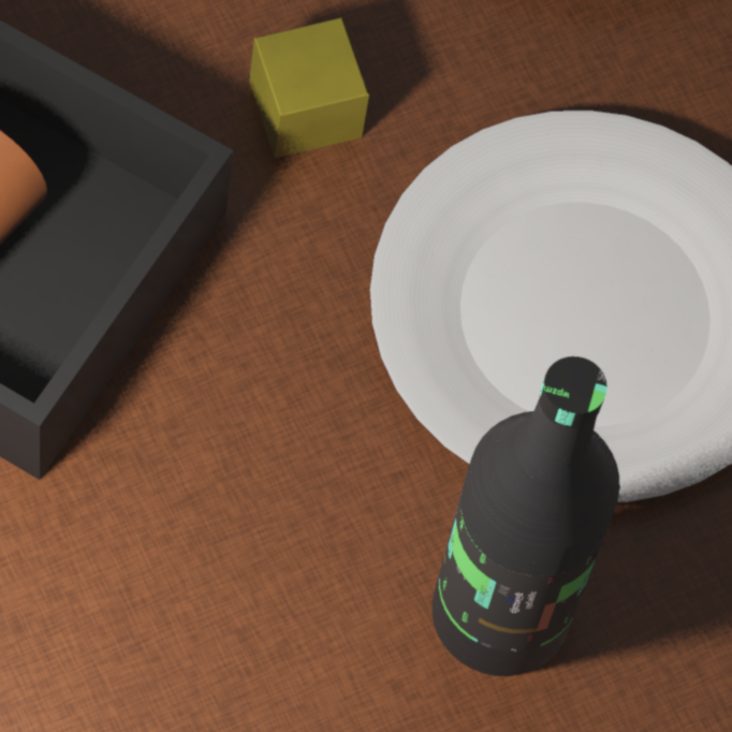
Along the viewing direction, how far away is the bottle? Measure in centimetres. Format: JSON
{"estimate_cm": 180}
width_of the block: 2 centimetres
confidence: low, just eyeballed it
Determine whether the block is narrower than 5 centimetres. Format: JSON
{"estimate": false}
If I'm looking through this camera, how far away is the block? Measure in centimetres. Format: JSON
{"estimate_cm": 206}
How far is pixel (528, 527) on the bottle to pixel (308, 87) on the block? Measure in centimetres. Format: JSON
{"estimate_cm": 37}
